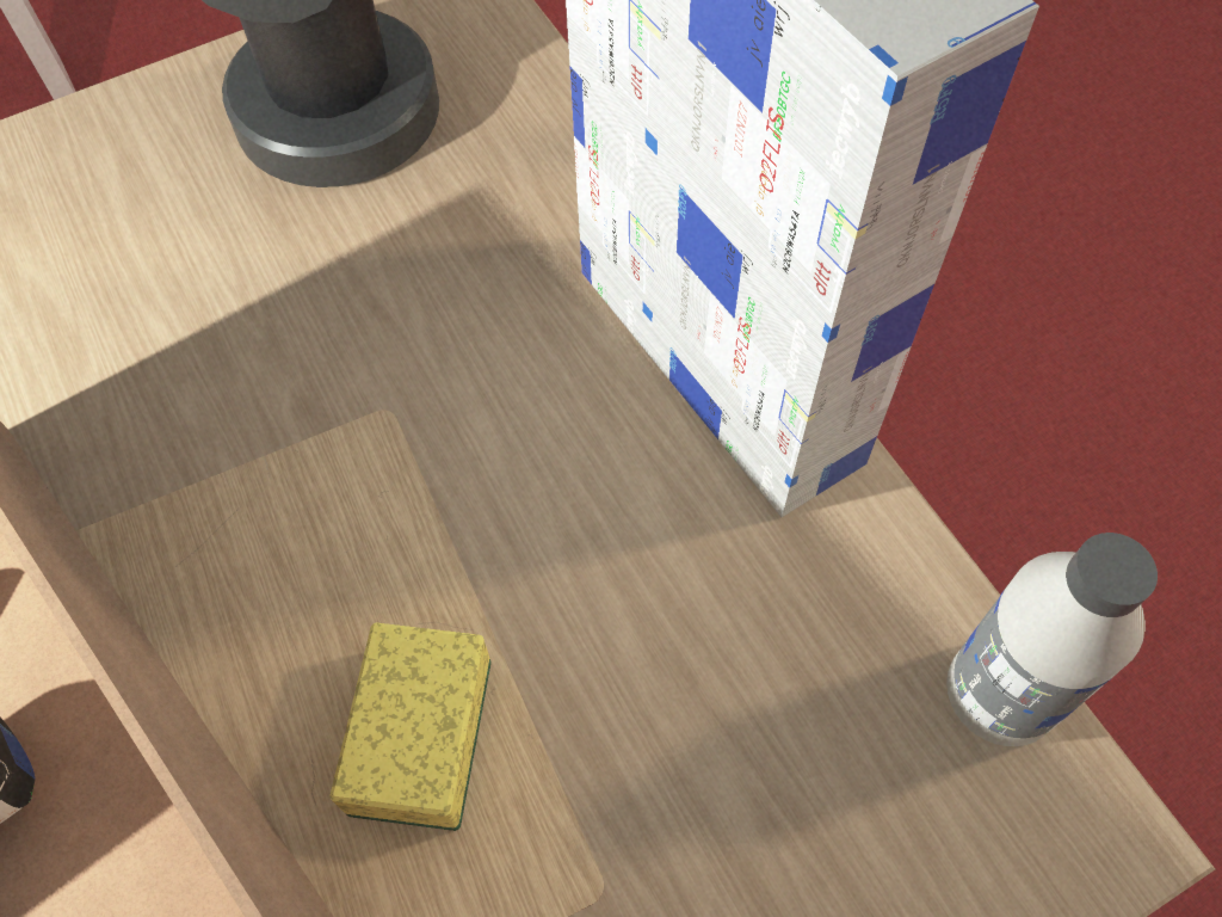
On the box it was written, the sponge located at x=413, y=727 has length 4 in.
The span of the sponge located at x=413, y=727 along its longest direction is 4 in.
